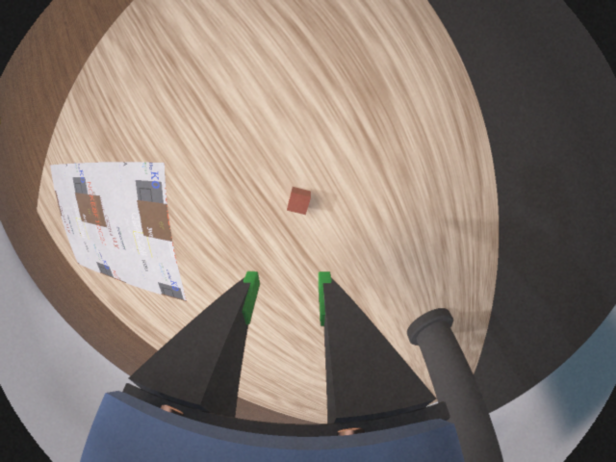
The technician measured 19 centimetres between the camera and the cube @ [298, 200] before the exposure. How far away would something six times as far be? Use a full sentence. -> That comes to 114 centimetres.
